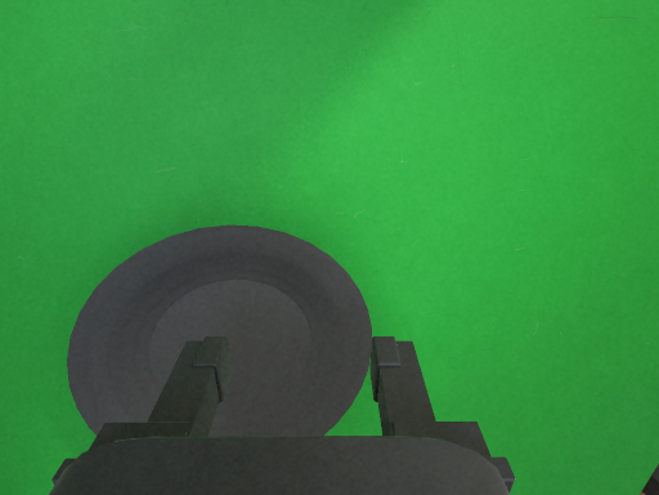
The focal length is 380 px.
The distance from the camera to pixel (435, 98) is 23 cm.
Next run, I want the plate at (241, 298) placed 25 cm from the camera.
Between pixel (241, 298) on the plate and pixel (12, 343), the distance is 13 cm.
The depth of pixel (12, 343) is 21 cm.
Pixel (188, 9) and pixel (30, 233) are 14 cm apart.
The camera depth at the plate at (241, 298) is 24 cm.
